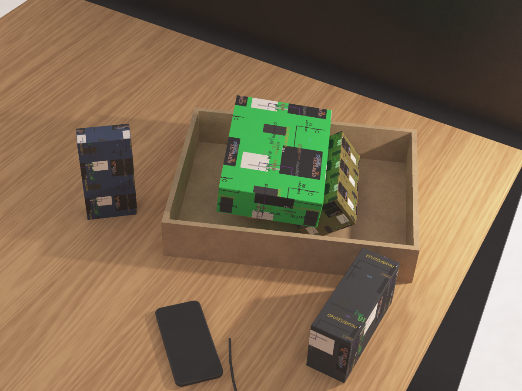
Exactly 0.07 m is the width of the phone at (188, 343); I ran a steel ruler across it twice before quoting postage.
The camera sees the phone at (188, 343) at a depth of 1.27 m.
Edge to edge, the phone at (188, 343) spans 0.07 m.
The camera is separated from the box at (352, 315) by 1.21 m.
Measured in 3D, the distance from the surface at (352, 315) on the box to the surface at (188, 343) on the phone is 0.24 m.
